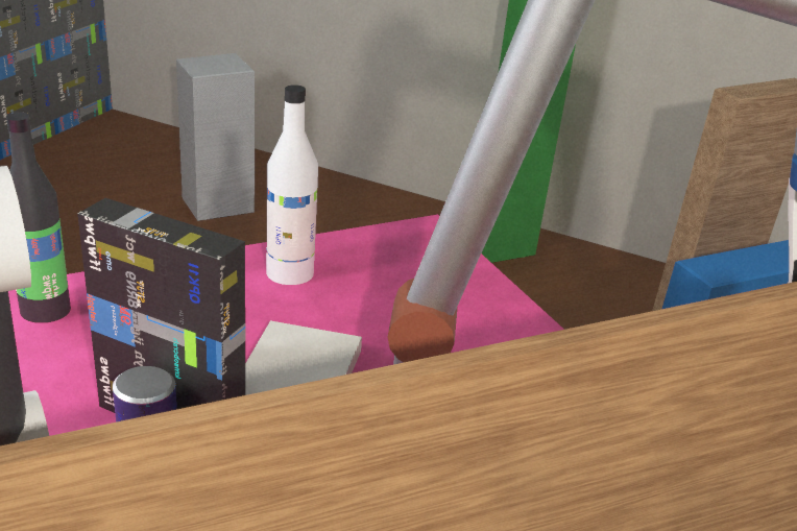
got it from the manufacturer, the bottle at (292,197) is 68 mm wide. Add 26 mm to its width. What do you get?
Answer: Going by the figure you gave, it's 94 mm.
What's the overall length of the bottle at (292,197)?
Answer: 283 mm.
